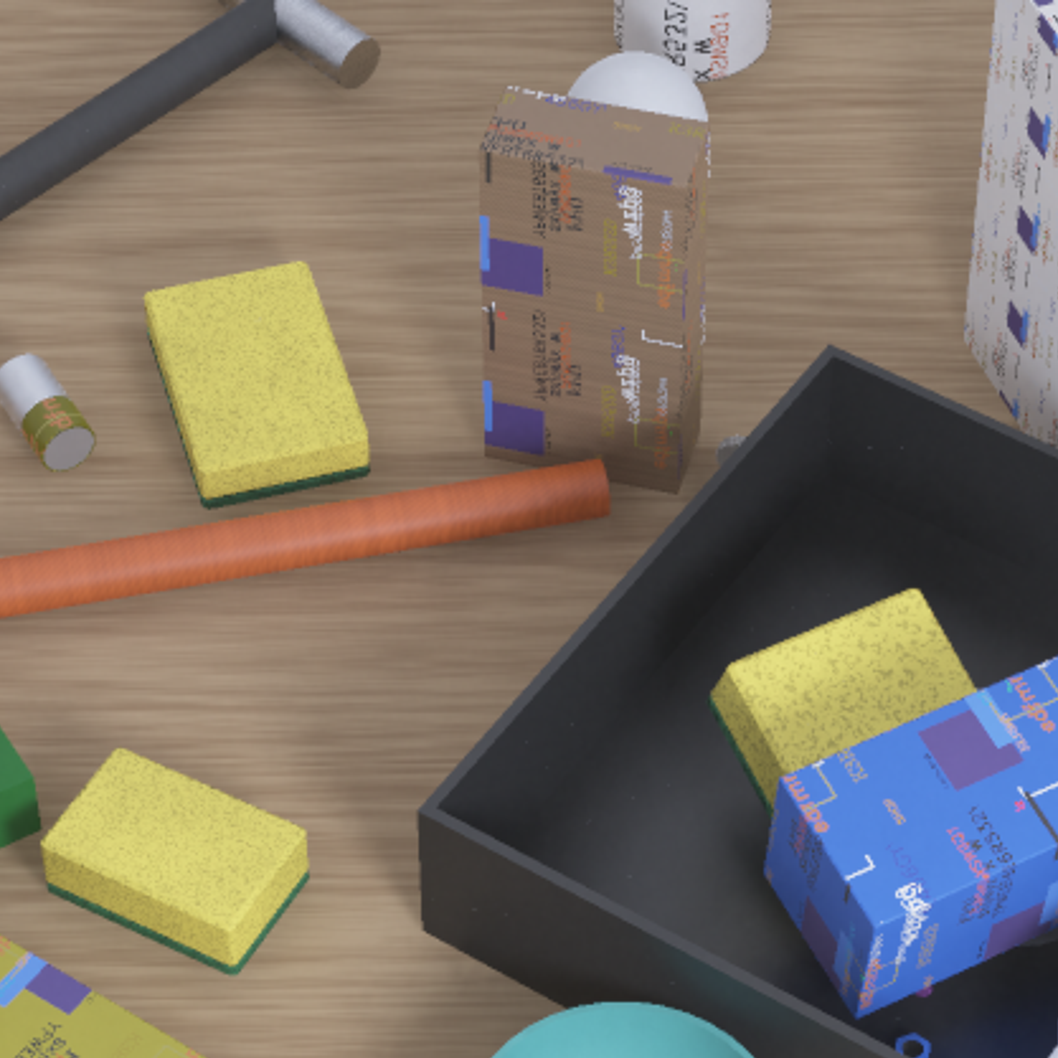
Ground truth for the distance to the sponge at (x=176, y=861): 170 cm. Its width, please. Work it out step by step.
Depth = 170.0 cm (your figure)
Opposite edges: (141, 932), (208, 787)
Span in pixels = sqrt((208 - 141)^2 + (932 - 787)^2) = 160 px
Focal length: about 4320 px
Actual span = depth * span in pixels / focal length = 170.0 * 160 / 4320 = 6.3 cm
